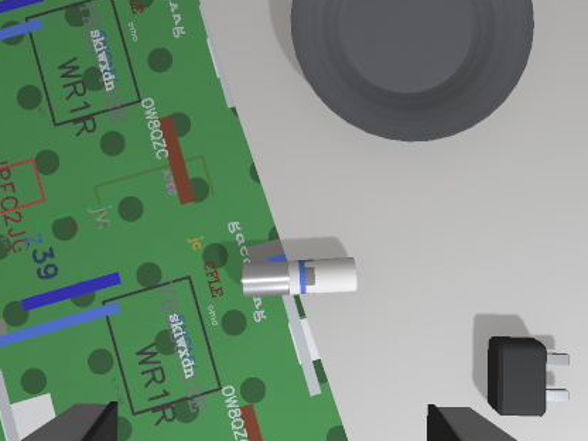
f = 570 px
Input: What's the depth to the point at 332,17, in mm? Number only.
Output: 360
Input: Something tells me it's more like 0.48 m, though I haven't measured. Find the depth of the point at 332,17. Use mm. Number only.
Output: 360
